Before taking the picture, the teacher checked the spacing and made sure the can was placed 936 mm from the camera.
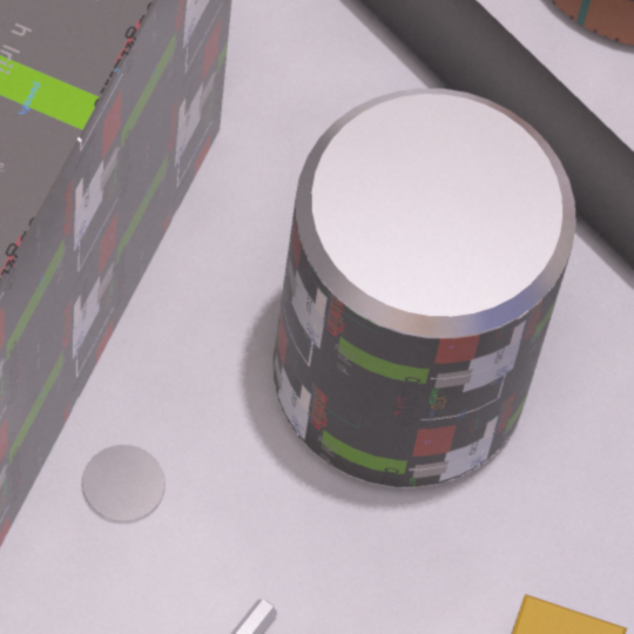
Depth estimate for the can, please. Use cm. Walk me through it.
Depth ≈ 93.6 cm, as given
There's nothing to calculate: the depth is 93.6 cm.
